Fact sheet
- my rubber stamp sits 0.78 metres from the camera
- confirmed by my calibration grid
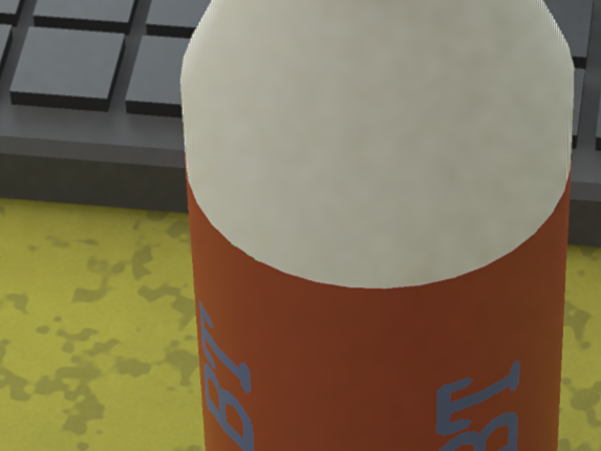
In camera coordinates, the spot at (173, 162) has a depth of 0.516 metres.
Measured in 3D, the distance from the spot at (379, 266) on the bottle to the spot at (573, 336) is 0.113 metres.
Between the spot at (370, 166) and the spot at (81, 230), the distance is 0.143 metres.
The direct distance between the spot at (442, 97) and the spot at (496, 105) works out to 0.008 metres.
